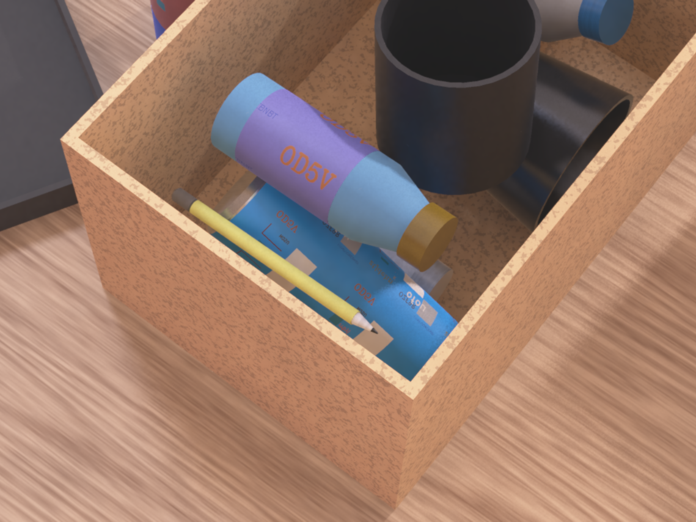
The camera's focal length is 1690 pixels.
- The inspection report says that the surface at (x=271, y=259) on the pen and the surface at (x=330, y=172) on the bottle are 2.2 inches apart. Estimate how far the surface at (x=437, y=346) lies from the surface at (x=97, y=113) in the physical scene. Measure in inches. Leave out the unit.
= 8
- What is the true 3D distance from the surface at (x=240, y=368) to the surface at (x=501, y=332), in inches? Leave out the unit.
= 5.4
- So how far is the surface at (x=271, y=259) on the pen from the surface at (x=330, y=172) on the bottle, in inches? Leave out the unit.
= 2.2
